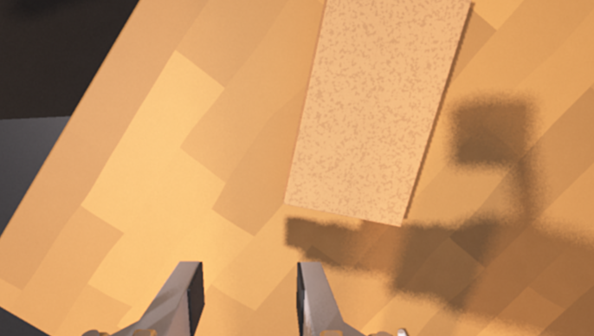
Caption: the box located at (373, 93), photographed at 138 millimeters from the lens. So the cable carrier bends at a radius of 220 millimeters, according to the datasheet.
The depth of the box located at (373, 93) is 138 millimeters.
